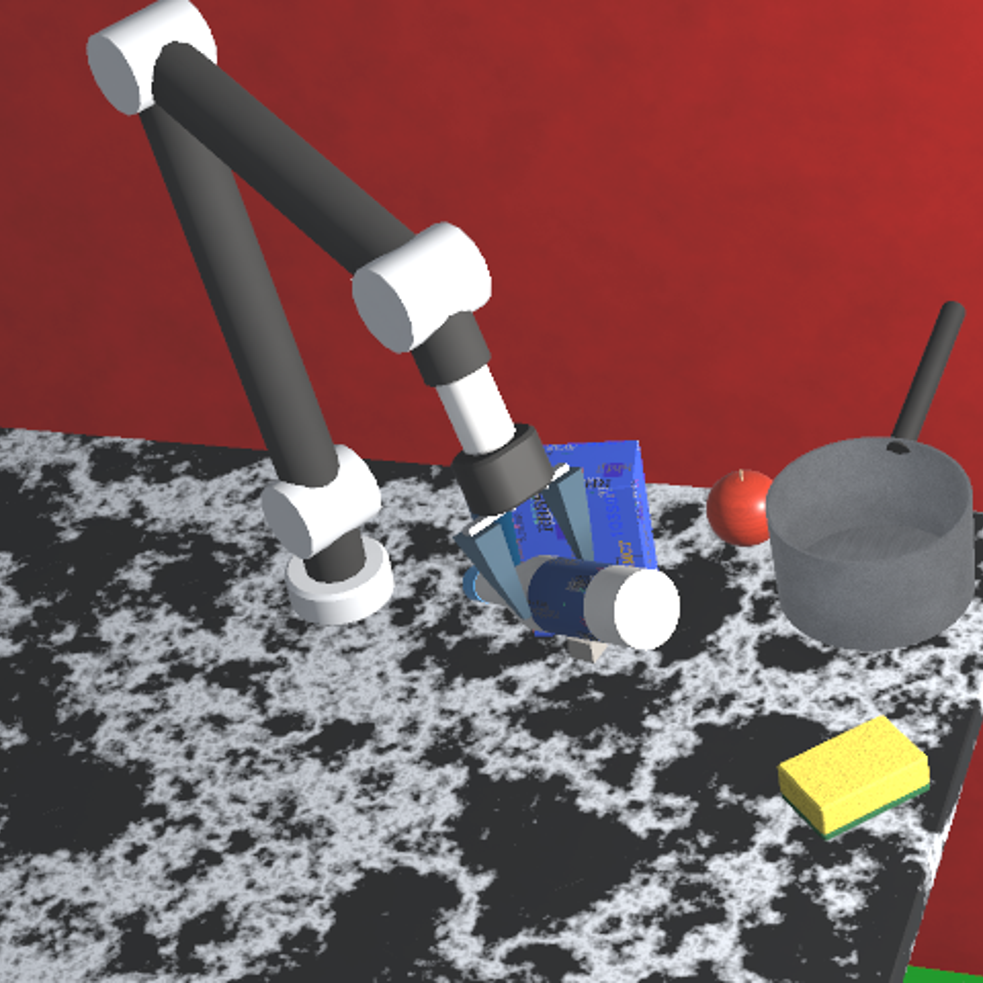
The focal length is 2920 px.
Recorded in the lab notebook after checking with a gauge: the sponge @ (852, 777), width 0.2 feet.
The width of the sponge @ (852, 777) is 0.2 feet.
